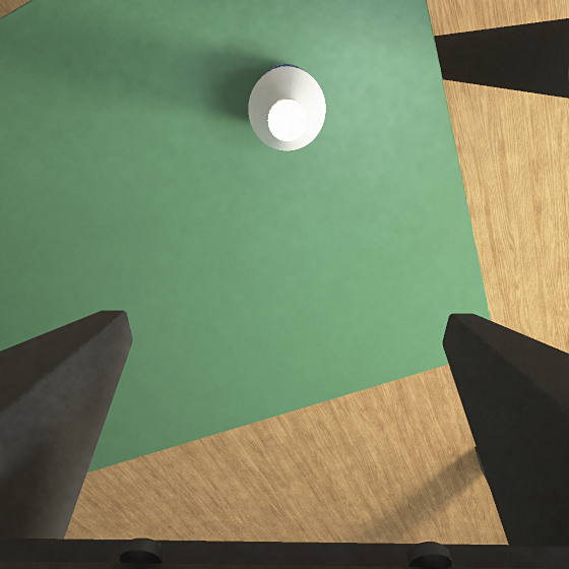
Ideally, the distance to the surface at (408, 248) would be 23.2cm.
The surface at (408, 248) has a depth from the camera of 59.1cm.
